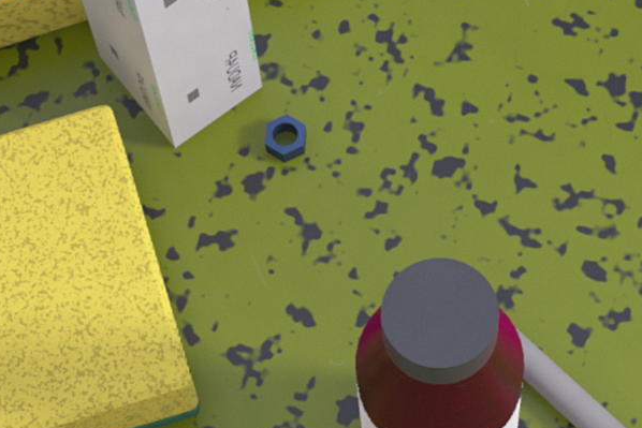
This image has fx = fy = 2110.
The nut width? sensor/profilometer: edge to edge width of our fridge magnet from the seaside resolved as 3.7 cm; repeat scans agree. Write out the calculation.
Distance ≈ 68.9 cm
Endpoints: (265, 136), (305, 139)
Span in the image = √((305 − 265)² + (139 − 136)²) = 40 px
Real span = distance × span in the image / focal length = 68.9 × 40 / 2110 = 1.3 cm
